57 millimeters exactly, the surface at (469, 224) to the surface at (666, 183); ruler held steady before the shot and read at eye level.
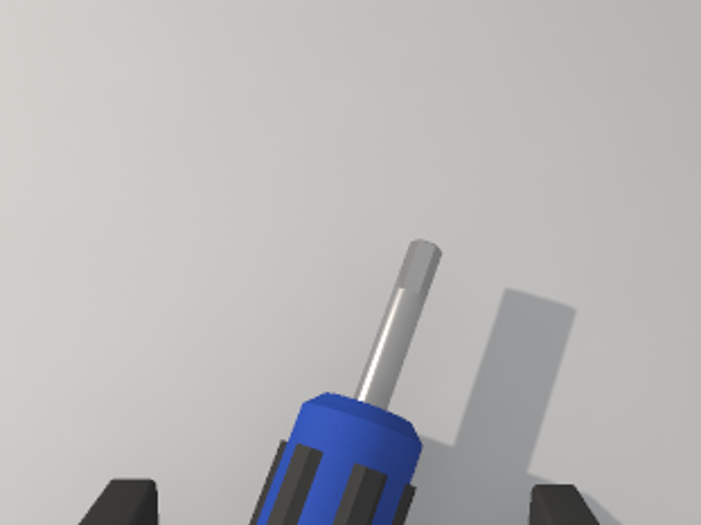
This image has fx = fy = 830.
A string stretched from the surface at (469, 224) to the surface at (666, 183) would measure 57 millimeters.
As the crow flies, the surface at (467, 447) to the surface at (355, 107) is 99 millimeters.
